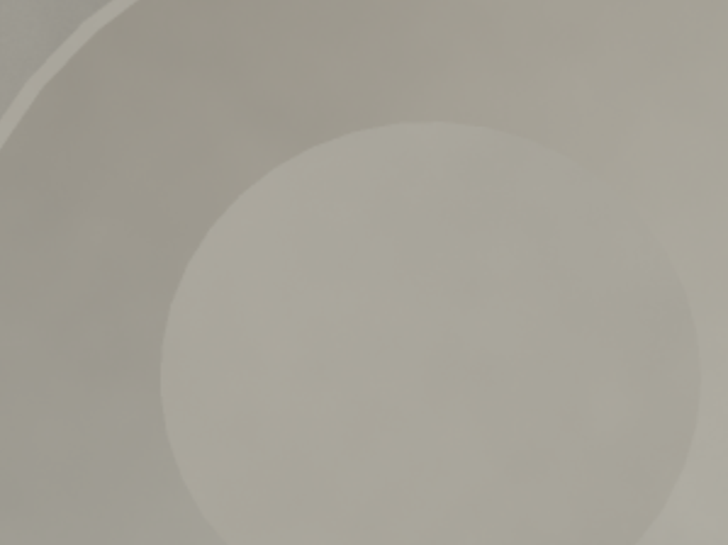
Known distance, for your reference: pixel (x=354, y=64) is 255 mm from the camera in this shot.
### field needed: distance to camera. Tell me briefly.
255 mm.

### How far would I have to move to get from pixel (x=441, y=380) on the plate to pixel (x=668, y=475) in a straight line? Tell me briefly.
Straight line: 40 mm.

